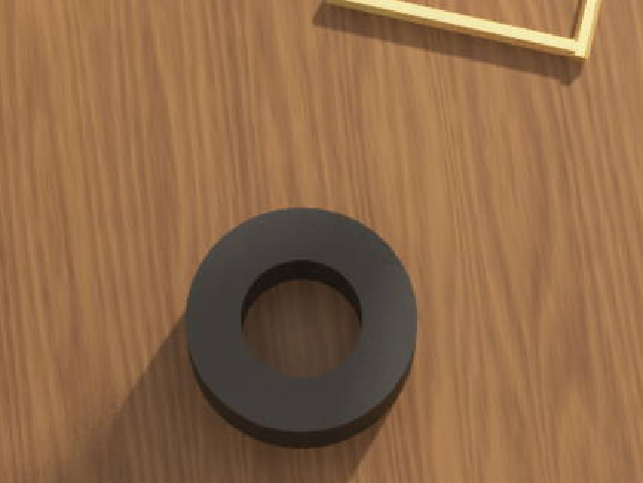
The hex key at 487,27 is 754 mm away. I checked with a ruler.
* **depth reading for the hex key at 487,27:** 754 mm.
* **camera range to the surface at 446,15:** 755 mm.
